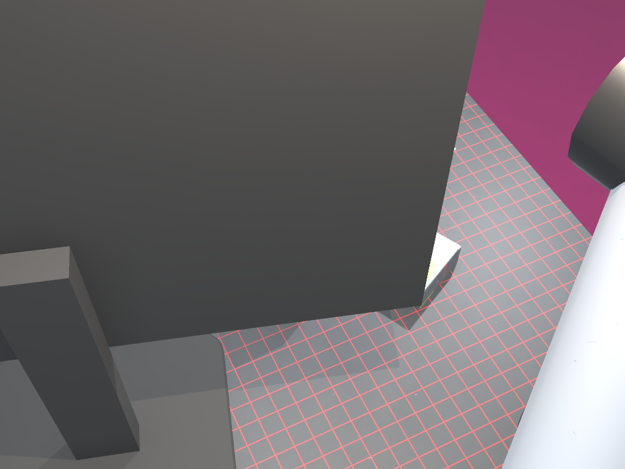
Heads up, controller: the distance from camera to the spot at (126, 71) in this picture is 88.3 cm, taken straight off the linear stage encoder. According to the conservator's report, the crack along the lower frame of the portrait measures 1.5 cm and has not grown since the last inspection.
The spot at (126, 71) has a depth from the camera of 88.3 cm.
